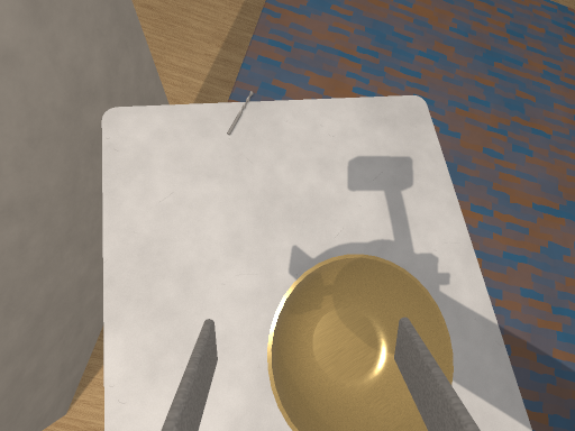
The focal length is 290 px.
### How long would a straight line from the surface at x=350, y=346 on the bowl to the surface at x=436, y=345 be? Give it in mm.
69 mm

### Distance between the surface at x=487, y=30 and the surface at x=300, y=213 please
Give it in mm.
388 mm

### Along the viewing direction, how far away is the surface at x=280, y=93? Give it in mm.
323 mm

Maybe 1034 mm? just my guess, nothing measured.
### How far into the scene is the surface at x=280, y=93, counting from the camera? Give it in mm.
323 mm

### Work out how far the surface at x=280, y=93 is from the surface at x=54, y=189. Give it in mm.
524 mm

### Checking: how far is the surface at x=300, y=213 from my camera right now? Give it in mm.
289 mm

